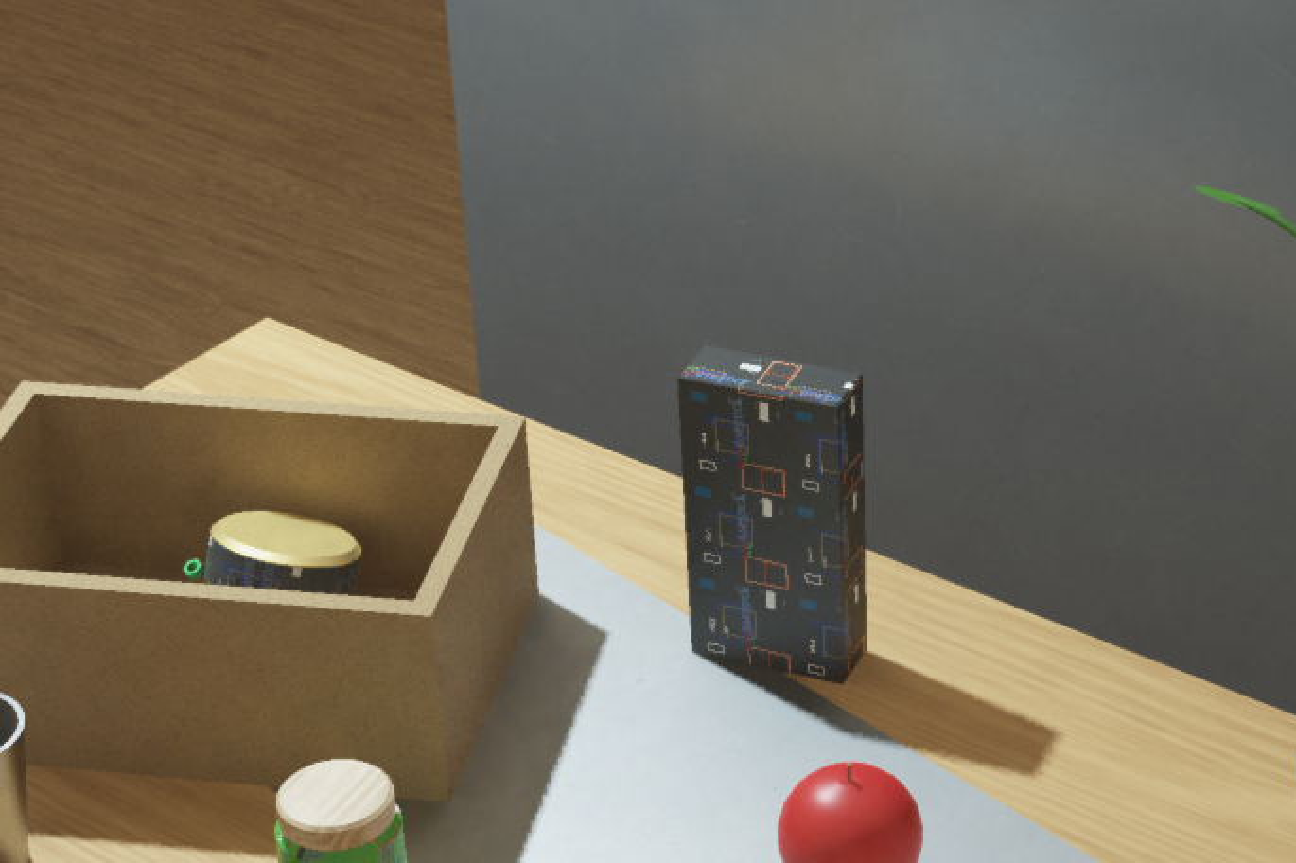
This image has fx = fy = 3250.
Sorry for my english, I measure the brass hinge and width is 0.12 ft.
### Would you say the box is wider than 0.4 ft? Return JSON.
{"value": false}

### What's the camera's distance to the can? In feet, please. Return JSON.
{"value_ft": 5.9}

